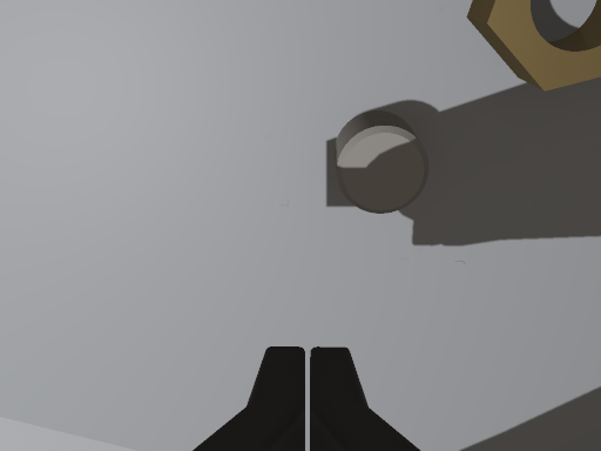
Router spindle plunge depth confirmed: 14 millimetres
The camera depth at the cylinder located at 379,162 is 153 millimetres.
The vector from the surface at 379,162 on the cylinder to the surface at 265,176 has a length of 39 millimetres.
